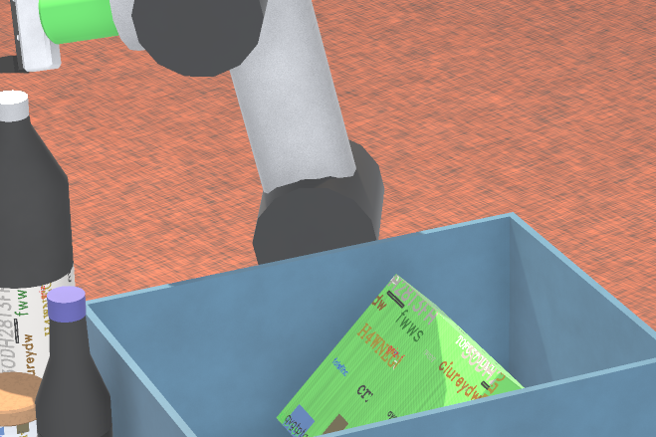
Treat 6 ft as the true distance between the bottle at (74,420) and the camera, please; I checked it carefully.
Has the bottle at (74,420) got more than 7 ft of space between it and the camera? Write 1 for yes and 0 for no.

0

